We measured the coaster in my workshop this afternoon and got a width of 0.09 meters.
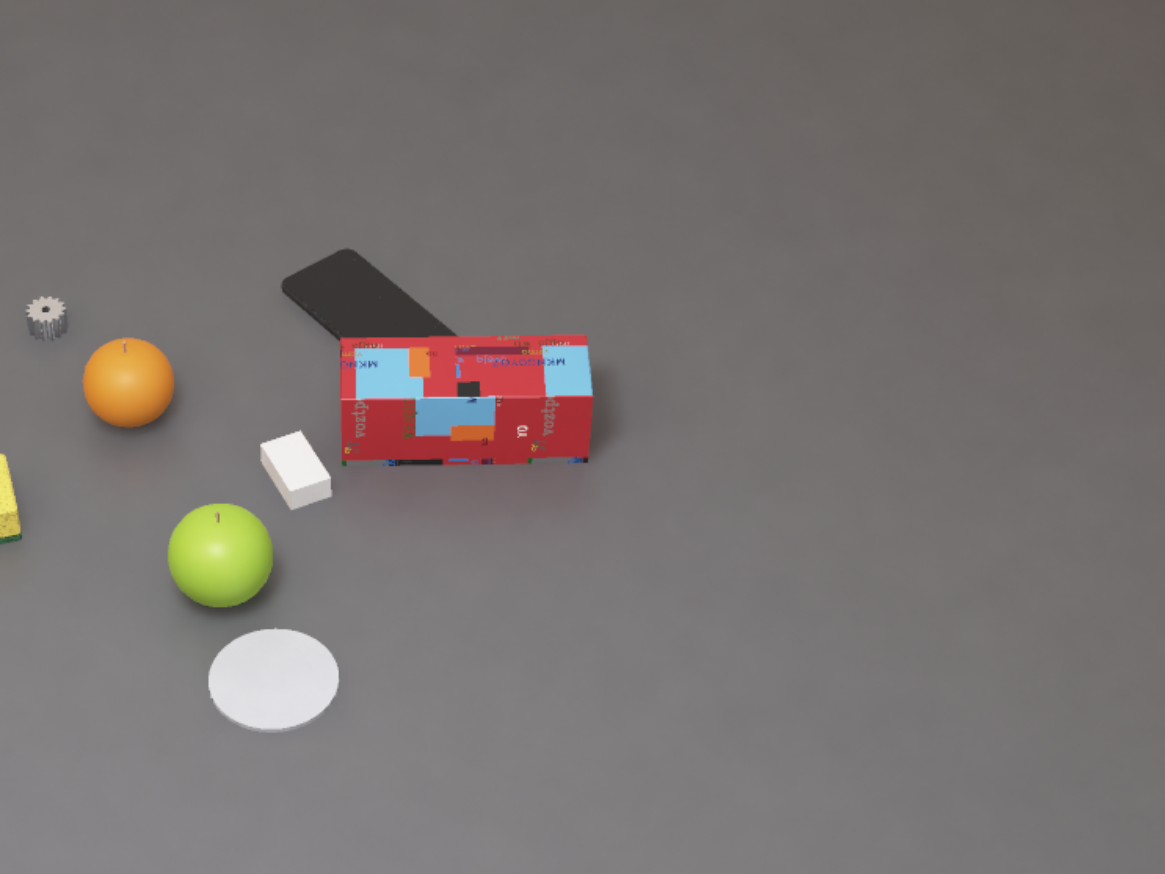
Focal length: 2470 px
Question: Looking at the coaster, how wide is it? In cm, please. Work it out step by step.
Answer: Physical size ≈ 9.0 cm (from the question)
There's nothing to calculate: the width is 9.0 cm.
